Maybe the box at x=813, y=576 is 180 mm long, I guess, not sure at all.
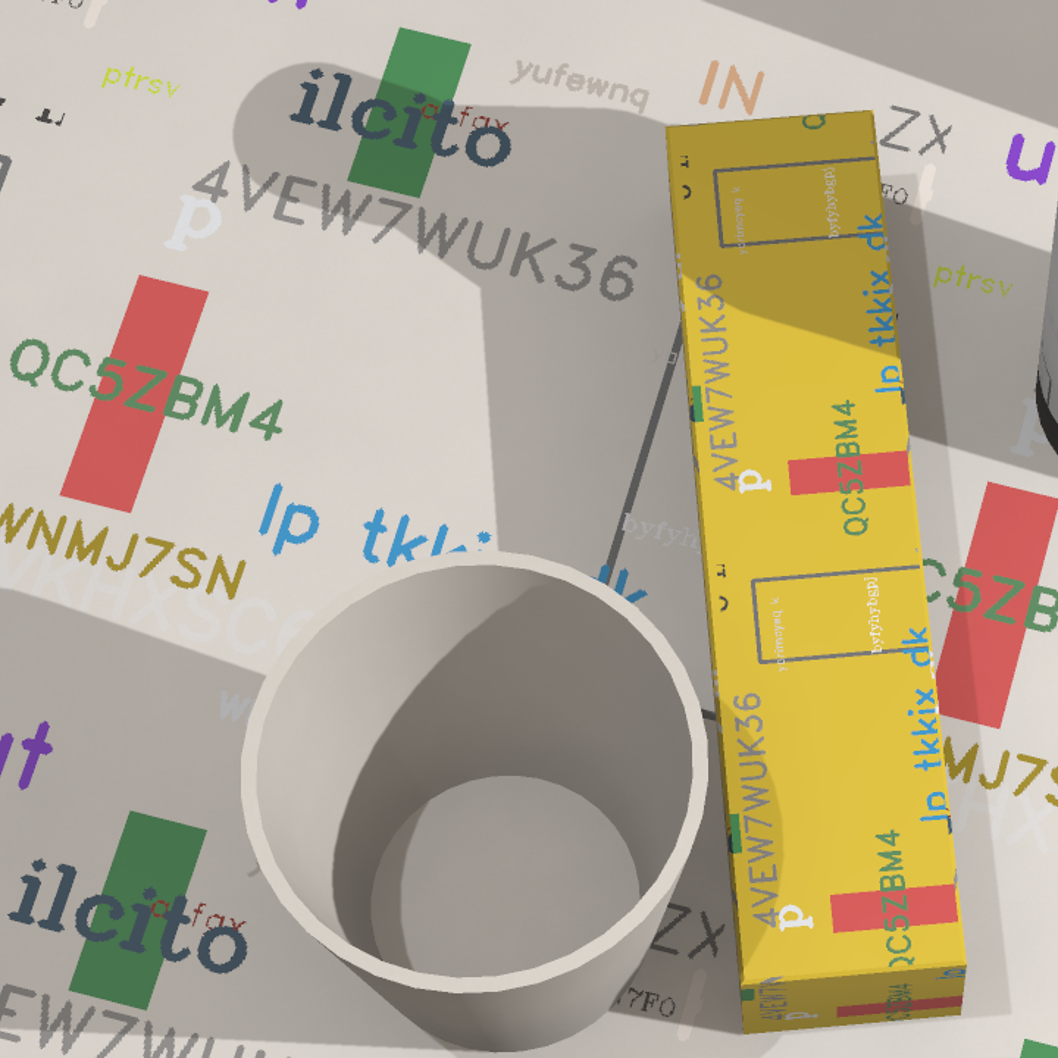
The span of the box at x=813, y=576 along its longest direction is 197 mm.
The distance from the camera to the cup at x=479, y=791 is 891 mm.
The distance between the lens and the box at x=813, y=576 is 873 mm.
